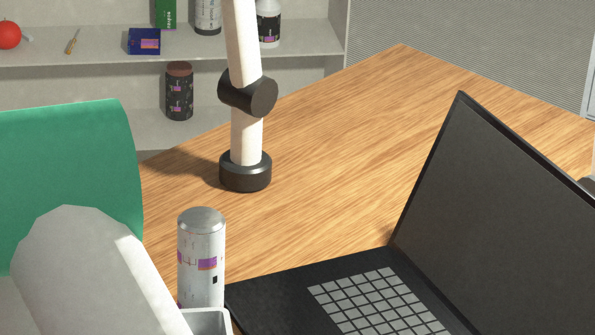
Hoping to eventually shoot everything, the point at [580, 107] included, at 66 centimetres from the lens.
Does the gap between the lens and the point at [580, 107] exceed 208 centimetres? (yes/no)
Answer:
yes
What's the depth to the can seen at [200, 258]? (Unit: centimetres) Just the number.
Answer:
136
